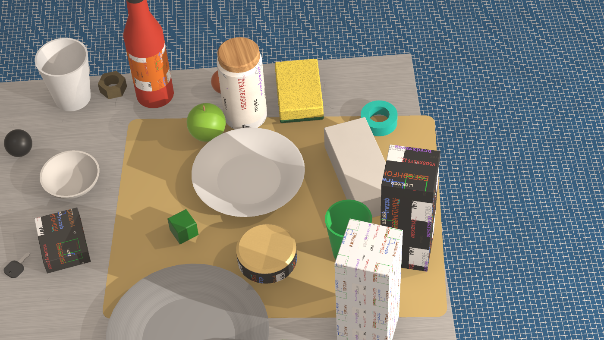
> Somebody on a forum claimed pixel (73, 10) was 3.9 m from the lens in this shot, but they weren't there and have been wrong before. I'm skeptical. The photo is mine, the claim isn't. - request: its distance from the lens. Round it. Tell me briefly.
Maybe 3.3 m.
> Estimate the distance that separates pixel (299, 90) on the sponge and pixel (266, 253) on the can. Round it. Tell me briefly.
It comes to 0.3 m.
